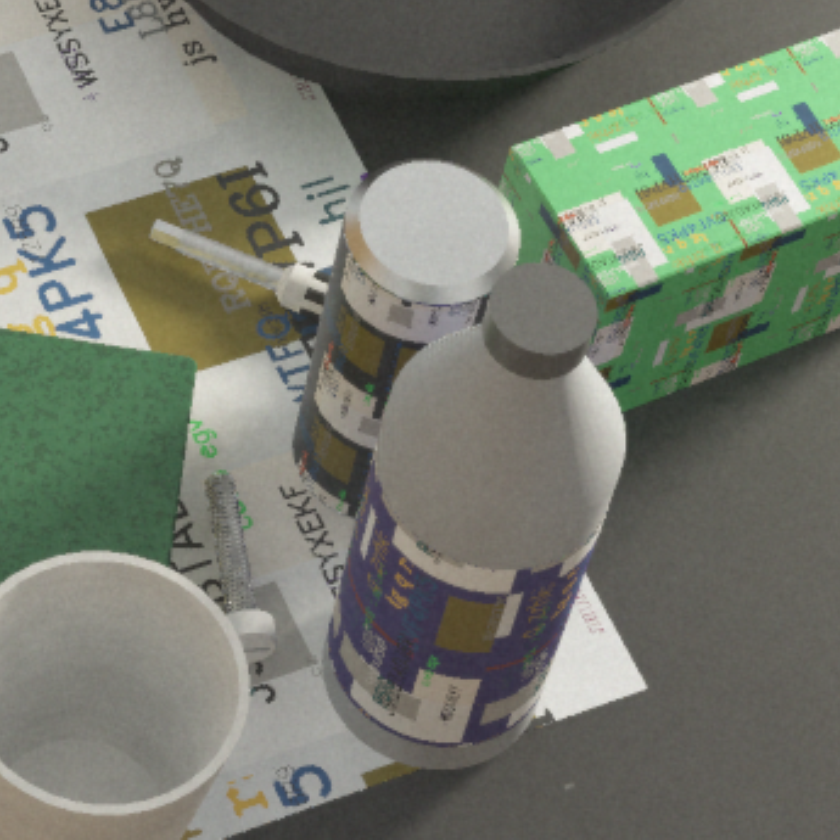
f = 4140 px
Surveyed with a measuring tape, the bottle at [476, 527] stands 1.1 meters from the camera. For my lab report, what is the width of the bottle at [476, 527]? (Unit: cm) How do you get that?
Depth = 110.0 cm (given)
Edges: (367, 477), (589, 551)
Span in pixels = √((589 − 367)² + (551 − 477)²) = 234 px
Real span = depth × span in pixels ÷ focal length = 110.0 × 234 ÷ 4140 = 6.2 cm
